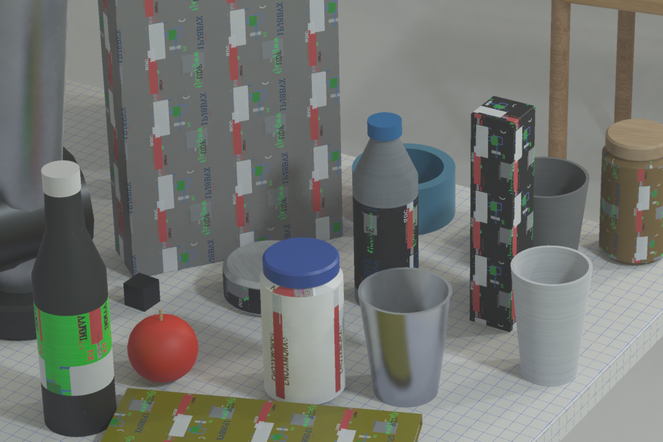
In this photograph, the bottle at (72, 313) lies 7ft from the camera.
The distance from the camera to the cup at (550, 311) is 7ft.
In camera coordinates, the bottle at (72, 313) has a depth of 7ft.
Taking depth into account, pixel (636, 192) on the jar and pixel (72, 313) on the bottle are 2ft apart.
